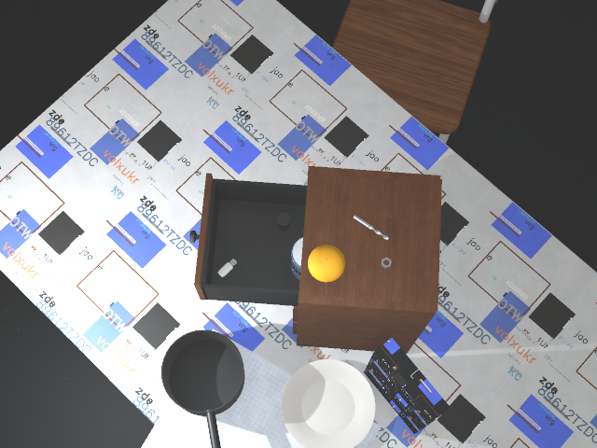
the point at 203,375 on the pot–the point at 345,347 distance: 0.4 m
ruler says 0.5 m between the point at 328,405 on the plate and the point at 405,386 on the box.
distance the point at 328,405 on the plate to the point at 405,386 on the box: 0.5 m
